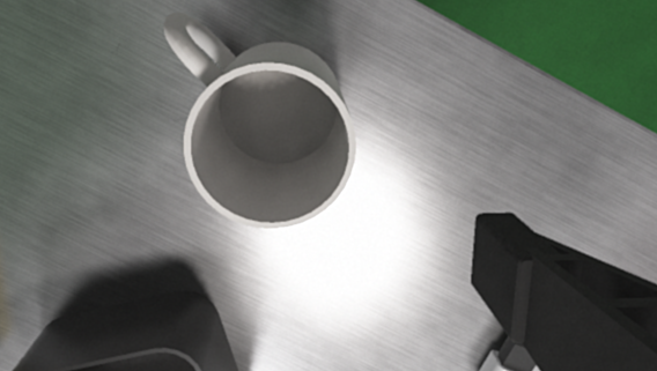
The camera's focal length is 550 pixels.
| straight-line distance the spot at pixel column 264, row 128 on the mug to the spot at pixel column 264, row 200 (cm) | 6 |
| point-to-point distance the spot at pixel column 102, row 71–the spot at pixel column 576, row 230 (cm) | 30 |
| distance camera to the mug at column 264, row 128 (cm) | 32 |
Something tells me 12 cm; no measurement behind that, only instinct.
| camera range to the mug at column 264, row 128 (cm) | 32 |
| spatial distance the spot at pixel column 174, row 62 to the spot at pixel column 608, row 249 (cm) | 29 |
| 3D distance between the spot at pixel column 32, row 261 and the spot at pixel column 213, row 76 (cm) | 21 |
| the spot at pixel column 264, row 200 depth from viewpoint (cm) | 27 |
